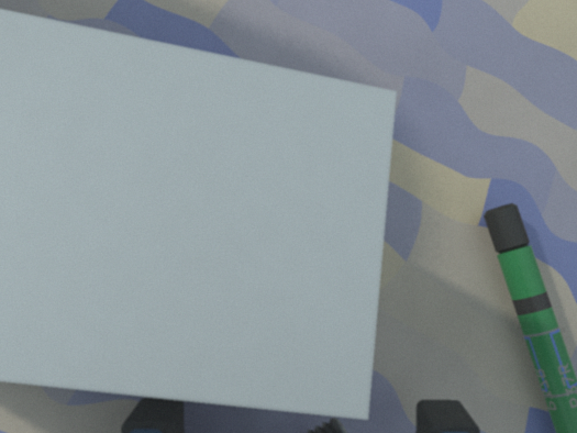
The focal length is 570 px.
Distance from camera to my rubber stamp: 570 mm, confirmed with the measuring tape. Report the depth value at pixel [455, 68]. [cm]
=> 17.2 centimeters
